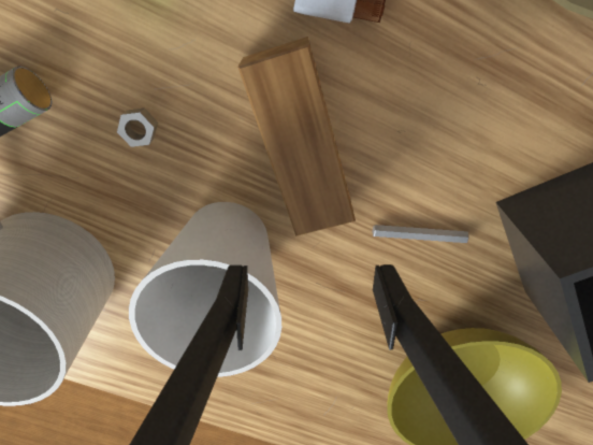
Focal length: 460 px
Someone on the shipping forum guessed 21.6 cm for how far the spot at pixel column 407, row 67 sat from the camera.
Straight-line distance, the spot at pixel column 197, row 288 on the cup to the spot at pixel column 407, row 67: 18.7 cm.
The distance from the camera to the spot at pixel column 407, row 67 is 26.1 cm.
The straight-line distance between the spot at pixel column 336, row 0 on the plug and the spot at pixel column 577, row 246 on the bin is 17.5 cm.
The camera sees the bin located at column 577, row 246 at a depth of 23.9 cm.
